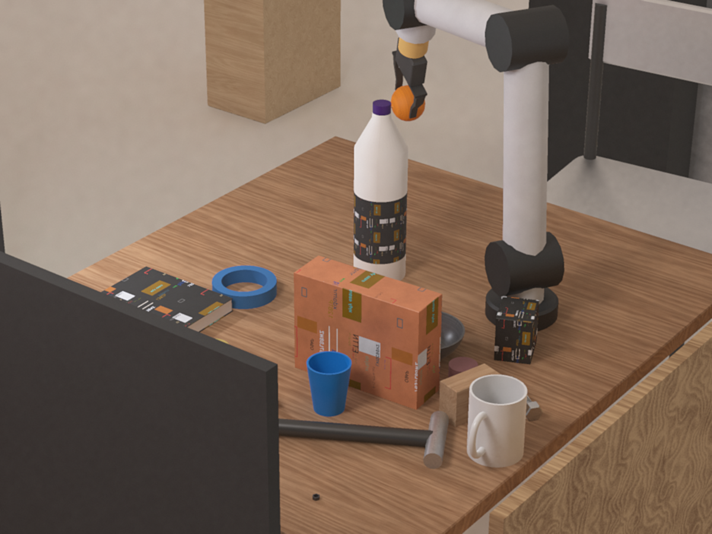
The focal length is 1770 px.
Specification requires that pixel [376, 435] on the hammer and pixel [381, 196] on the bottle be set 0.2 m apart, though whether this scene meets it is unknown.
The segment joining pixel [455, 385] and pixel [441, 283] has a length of 0.4 m.
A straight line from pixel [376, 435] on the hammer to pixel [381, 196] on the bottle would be 0.5 m long.
